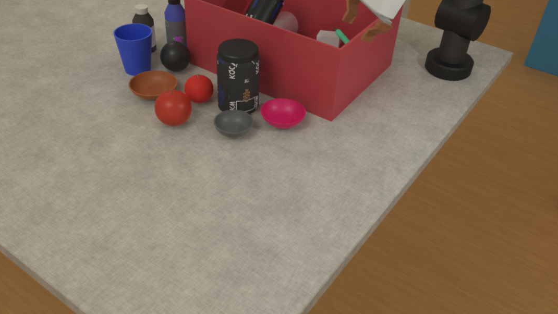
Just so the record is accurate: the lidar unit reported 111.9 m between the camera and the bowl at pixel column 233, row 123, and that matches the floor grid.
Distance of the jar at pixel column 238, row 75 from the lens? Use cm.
107.4 centimetres.
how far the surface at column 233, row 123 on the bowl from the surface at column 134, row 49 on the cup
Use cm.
29.4 centimetres.
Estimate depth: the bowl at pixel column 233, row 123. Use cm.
That 111.9 m doesn't fit this picture. I'd estimate 111.9 centimetres.
